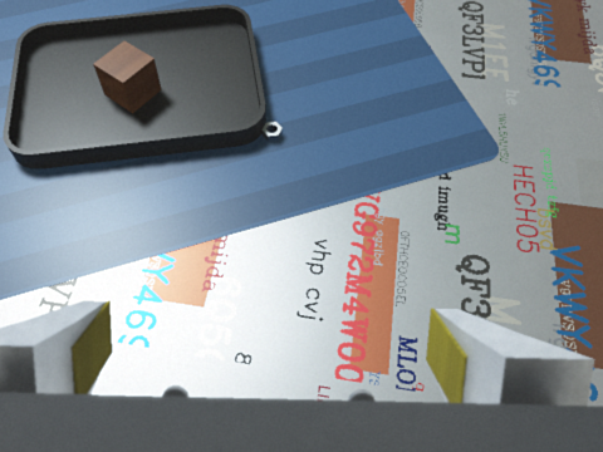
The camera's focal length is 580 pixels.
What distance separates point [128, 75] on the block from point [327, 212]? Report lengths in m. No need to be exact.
Looks like 0.17 m.
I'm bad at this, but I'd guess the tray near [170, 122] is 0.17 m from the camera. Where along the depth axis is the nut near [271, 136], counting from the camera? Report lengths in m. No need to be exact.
That's 0.42 m.
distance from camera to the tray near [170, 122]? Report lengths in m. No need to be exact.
I'd say 0.43 m.
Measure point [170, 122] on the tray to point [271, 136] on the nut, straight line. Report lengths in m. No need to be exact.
approx 0.08 m
